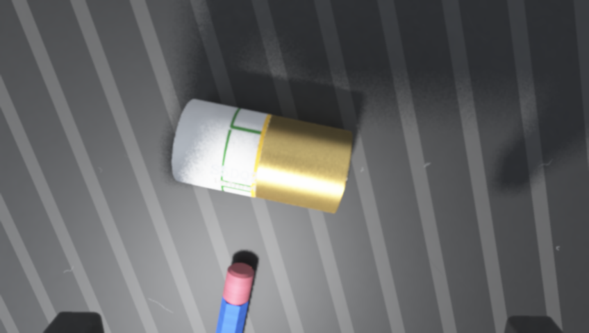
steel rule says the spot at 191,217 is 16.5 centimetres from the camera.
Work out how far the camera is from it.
16.5 centimetres.
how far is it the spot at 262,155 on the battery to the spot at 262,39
4.5 centimetres.
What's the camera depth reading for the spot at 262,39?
14.6 centimetres.
